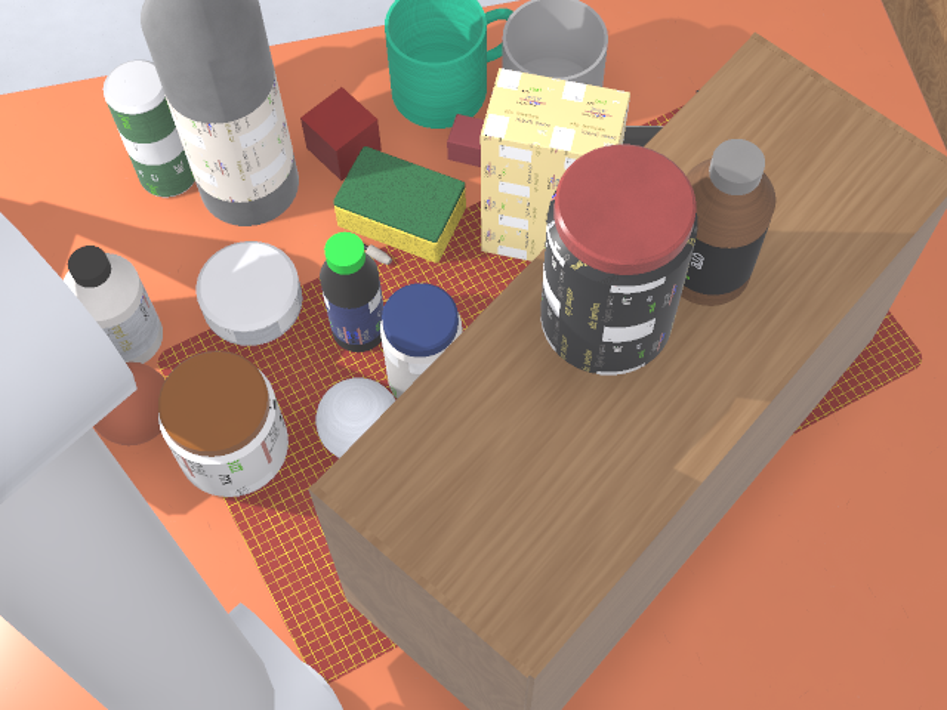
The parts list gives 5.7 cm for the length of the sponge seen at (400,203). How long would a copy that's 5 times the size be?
That comes to 28.5 cm.
